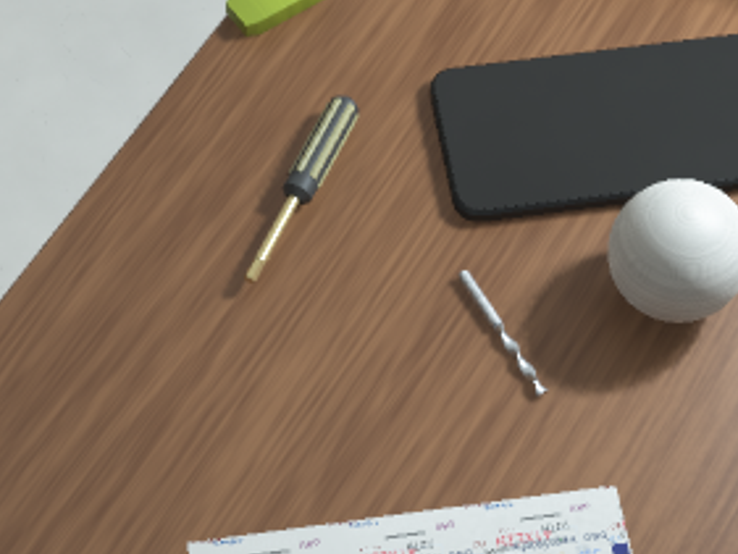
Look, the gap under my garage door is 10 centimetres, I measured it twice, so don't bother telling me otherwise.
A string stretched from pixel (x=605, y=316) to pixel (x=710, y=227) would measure 7 centimetres.
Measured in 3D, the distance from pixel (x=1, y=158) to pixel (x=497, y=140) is 104 centimetres.
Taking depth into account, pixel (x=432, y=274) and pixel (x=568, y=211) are 7 centimetres apart.
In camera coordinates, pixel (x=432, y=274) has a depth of 81 centimetres.
